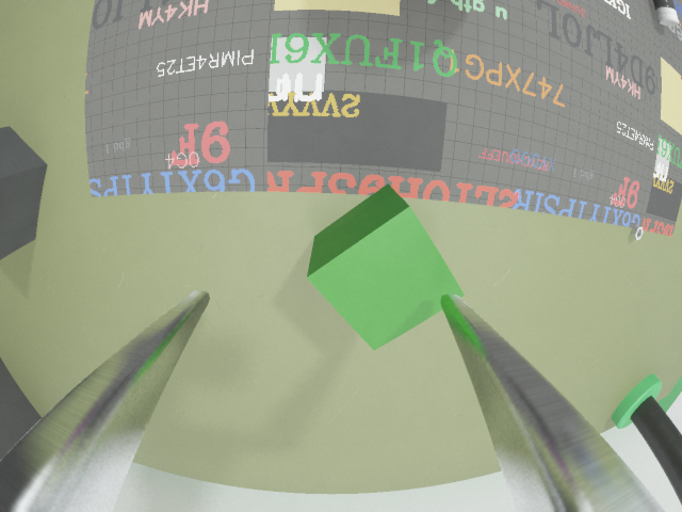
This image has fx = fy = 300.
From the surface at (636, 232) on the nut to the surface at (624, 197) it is 3 cm.
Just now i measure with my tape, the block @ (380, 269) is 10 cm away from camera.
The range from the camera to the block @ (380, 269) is 10 cm.
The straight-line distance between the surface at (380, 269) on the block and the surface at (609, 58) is 19 cm.
